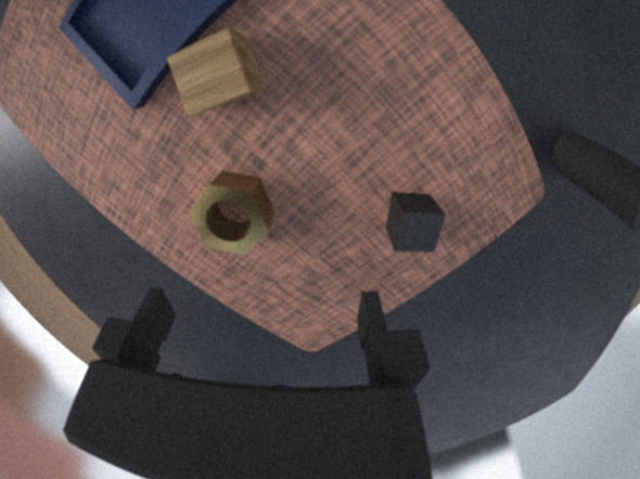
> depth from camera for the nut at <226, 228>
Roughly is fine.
approximately 15 centimeters
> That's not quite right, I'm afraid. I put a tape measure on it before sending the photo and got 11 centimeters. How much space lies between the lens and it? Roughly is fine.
11 centimeters
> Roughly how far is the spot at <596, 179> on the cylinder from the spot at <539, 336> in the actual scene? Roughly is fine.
approximately 20 centimeters
